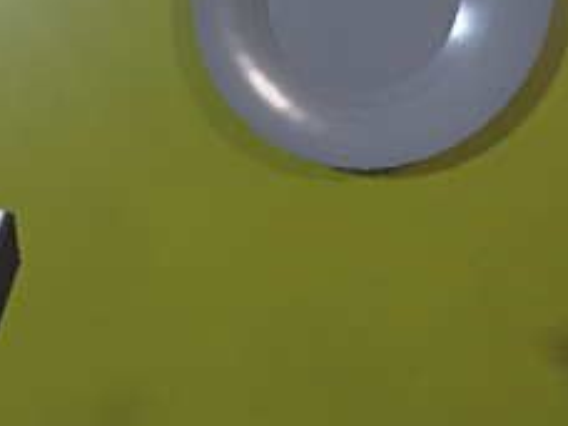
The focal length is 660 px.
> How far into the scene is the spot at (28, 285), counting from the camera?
Approximately 31 centimeters.
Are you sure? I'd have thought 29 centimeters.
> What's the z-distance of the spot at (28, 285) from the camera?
Approximately 31 centimeters.
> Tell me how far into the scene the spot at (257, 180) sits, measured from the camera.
Approximately 30 centimeters.
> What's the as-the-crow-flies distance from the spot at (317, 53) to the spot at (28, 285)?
Approximately 18 centimeters.
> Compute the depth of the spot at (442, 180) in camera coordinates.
Approximately 31 centimeters.
